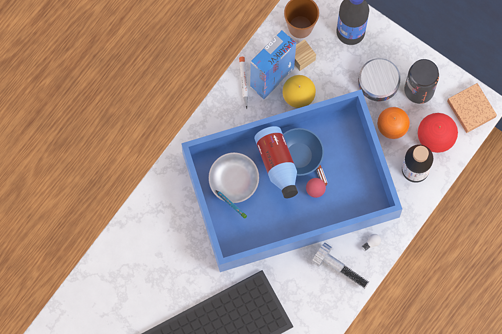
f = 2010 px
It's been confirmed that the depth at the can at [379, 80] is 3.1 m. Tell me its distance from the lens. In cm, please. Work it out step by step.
Distance ≈ 310.0 cm (given)
So the depth is 310.0 cm.
